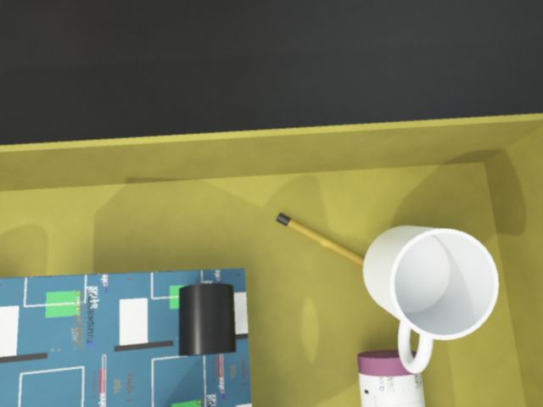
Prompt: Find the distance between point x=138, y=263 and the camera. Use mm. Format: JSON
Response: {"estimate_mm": 443}

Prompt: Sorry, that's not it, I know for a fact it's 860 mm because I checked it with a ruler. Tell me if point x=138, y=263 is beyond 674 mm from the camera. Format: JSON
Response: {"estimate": true}

